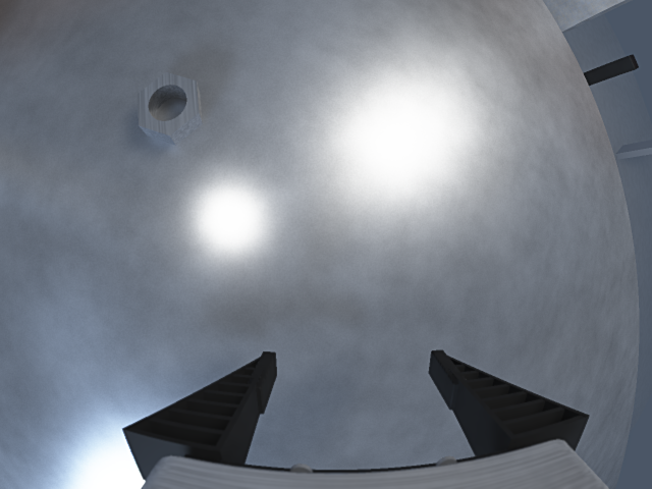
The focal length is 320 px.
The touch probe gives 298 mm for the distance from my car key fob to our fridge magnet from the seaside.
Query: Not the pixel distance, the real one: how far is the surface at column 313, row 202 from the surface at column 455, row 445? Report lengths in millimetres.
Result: 221 mm
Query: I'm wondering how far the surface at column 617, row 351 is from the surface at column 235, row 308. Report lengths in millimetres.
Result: 485 mm
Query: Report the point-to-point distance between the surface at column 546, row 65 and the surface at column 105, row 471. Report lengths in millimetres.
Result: 514 mm
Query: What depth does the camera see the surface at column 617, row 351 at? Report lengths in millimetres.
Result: 286 mm
